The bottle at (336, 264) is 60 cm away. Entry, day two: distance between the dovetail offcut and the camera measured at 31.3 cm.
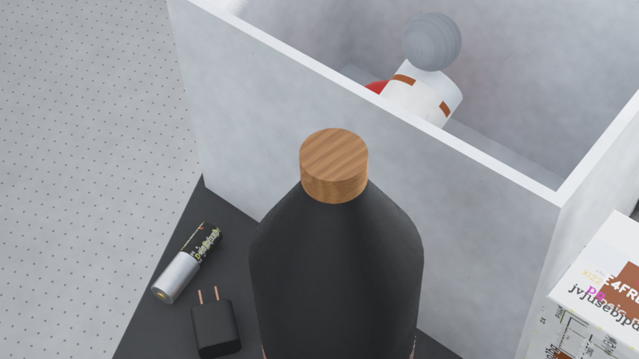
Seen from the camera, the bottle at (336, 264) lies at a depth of 60 cm.
